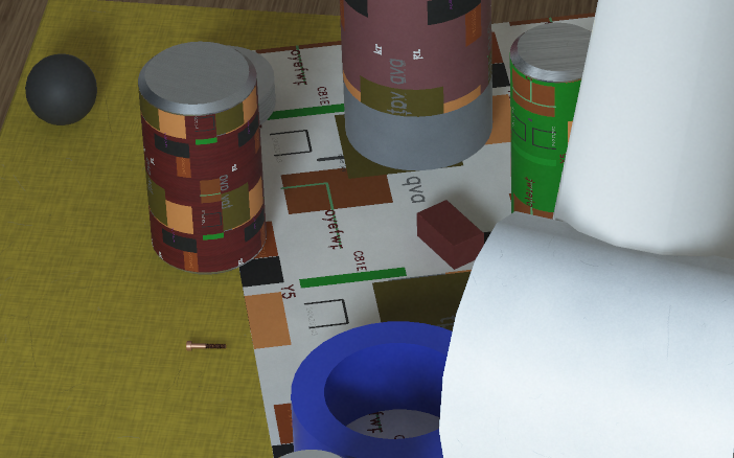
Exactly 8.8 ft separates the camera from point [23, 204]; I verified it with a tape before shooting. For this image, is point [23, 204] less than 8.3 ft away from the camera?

No

